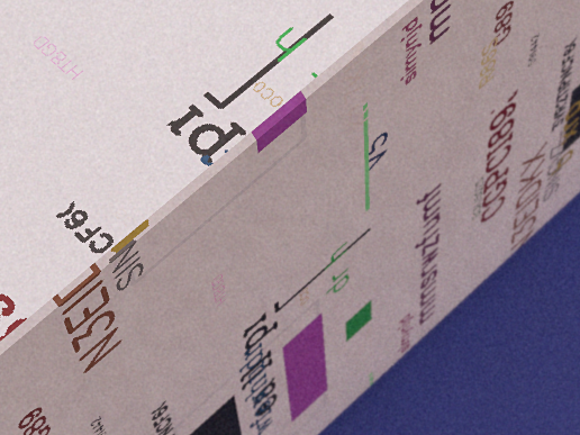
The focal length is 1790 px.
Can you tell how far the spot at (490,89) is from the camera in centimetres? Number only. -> 23.8
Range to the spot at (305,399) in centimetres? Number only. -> 26.4
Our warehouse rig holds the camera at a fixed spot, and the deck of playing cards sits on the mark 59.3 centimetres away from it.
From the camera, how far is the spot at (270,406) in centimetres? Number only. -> 25.5
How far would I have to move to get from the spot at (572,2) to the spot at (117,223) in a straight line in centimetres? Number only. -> 8
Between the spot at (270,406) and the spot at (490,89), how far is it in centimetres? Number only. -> 5.6
